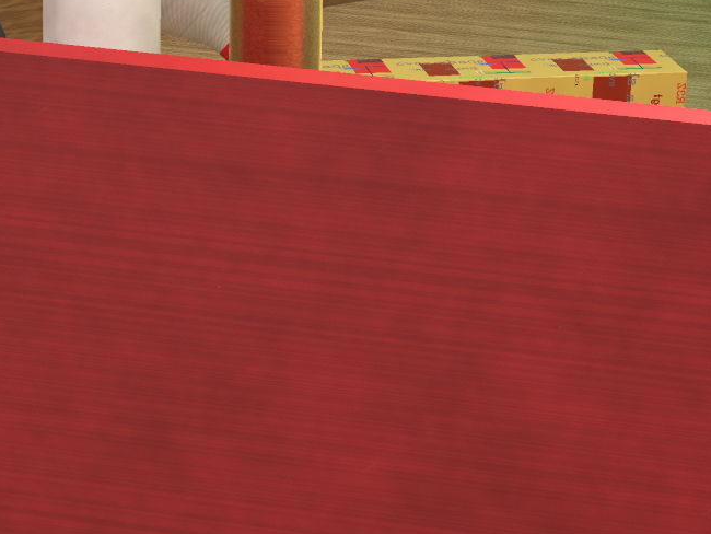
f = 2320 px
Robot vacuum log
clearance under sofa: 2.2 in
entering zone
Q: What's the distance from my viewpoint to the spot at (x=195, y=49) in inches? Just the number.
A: 202.7
